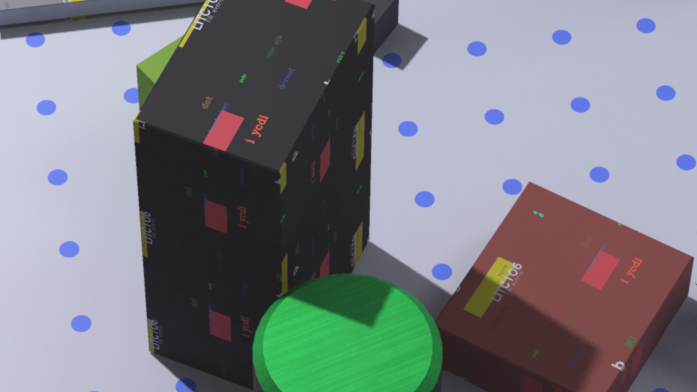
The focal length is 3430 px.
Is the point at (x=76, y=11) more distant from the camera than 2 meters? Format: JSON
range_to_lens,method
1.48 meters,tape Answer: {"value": false}
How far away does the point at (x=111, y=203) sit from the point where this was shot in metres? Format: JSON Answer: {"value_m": 1.43}
